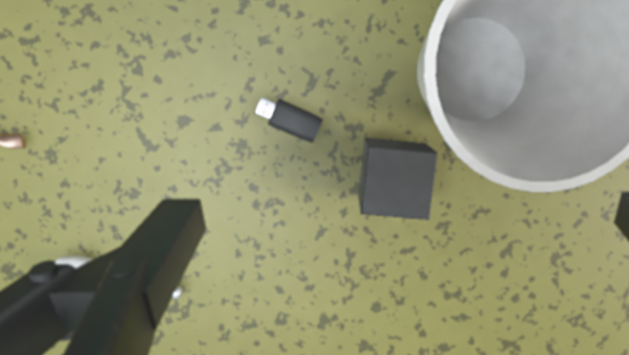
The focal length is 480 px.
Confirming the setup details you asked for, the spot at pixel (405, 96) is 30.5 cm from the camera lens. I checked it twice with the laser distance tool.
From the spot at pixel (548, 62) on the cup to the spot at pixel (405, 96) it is 8.8 cm.
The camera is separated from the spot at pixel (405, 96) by 30.5 cm.
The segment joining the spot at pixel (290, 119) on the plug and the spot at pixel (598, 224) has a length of 22.2 cm.
